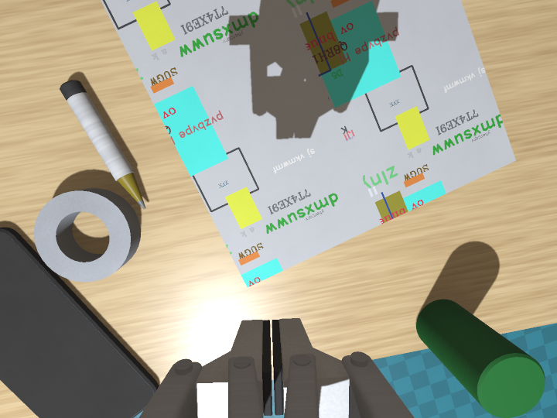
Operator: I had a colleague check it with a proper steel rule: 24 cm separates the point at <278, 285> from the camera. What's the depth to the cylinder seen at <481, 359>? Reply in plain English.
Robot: That's 18.4 cm.
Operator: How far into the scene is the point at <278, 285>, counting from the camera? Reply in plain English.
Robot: I'll go with the given 24 cm.
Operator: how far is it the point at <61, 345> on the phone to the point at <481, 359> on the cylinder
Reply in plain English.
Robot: Straight line: 25.9 cm.
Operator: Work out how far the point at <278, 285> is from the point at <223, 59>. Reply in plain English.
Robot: It comes to 15.4 cm.
